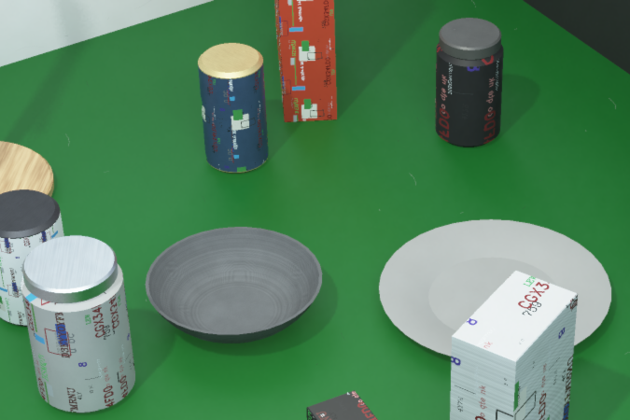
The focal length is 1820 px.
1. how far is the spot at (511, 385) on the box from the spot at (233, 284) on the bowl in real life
The straight-line distance between the spot at (233, 284) on the bowl and the spot at (511, 385) on the box is 0.41 meters.
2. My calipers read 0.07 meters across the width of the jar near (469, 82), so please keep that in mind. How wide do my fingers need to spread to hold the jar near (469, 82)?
Measured across, the jar near (469, 82) comes to 0.07 meters.
